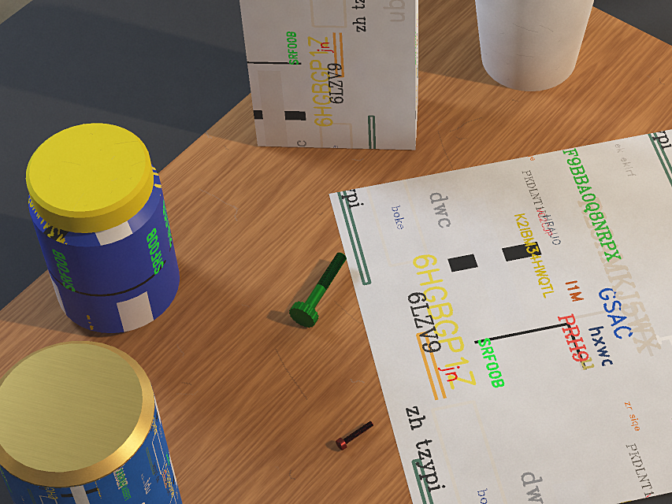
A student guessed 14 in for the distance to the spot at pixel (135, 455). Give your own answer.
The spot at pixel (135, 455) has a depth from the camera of 22.4 in.
